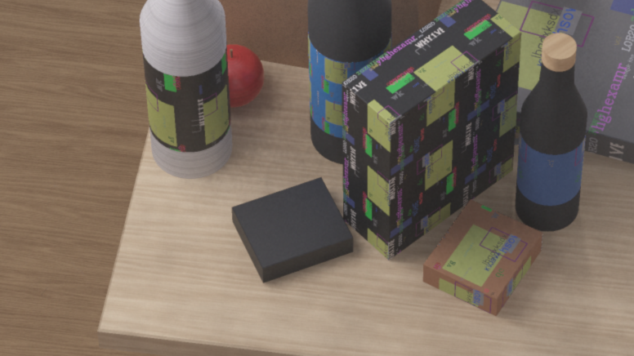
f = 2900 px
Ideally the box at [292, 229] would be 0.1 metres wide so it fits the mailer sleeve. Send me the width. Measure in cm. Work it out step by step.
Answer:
Distance ≈ 264.9 cm
Endpoints: (244, 246), (340, 213)
Span in the image = √((340 - 244)² + (246 - 213)²) = 102 px
True span = distance × span in the image / focal length = 264.9 × 102 / 2900 = 9.3 cm
